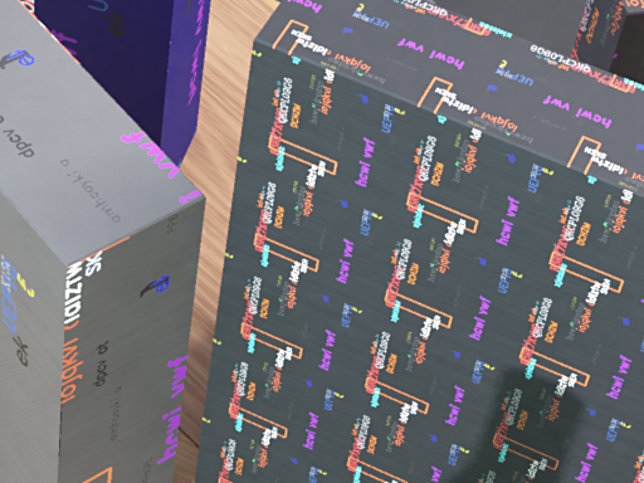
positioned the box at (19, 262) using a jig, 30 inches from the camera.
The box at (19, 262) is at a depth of 30 inches.
